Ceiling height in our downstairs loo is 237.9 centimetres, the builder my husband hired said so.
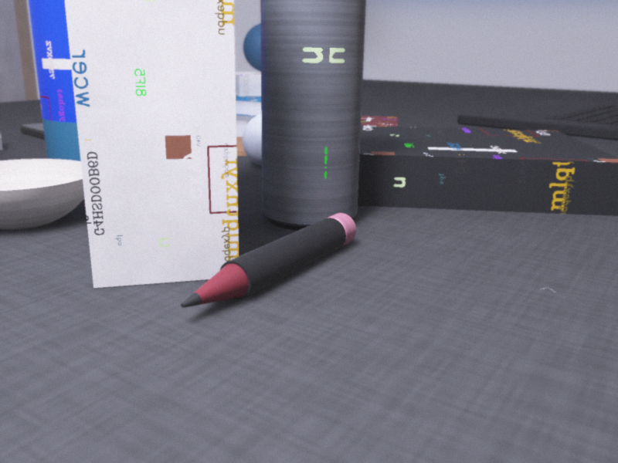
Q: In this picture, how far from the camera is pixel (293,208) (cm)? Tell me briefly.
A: It's 30.5 centimetres away.
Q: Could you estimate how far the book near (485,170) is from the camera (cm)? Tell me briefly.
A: Approximately 35 centimetres.
